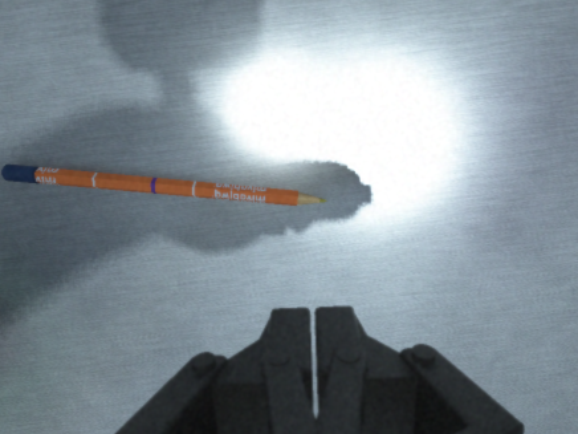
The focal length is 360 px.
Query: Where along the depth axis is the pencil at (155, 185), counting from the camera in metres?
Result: ~0.167 meters
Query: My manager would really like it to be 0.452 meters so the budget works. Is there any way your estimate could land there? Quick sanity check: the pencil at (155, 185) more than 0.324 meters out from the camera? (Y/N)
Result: N
